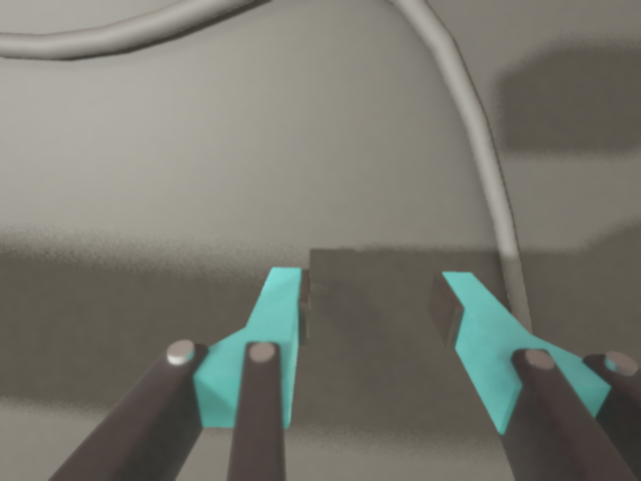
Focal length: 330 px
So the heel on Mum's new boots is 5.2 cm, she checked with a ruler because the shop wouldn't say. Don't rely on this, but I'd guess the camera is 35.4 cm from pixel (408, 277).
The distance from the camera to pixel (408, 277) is 11.6 cm.
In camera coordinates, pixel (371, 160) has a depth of 9.9 cm.
